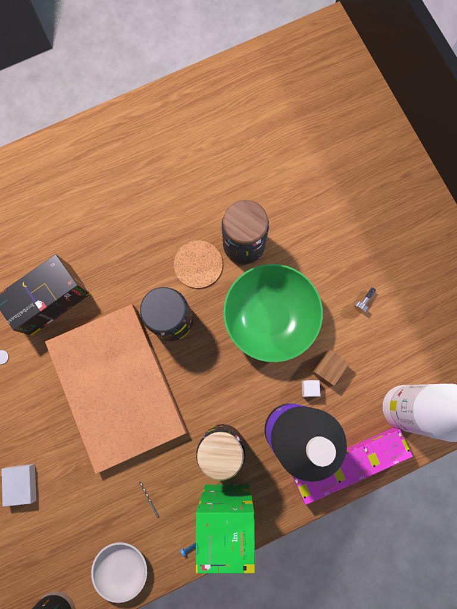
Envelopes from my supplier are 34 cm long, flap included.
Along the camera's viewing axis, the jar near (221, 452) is 71 cm out.
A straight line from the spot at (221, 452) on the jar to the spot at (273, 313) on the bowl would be 27.4 cm long.
